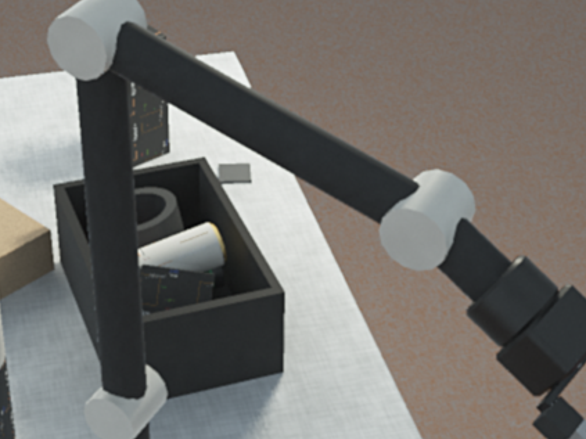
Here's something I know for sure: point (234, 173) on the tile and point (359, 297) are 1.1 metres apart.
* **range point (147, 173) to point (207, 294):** 0.23 metres
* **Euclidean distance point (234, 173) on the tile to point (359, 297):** 1.1 metres
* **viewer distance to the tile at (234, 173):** 2 metres
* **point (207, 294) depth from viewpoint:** 1.64 metres
